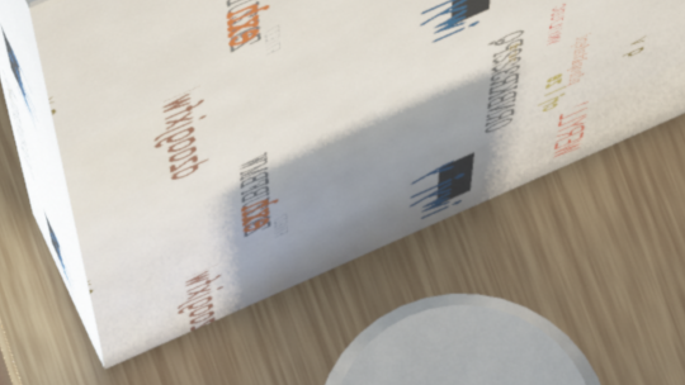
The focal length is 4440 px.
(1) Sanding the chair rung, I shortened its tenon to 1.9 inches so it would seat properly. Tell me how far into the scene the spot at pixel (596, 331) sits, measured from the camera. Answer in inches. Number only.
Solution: 48.1
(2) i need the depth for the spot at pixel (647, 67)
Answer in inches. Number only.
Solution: 46.3
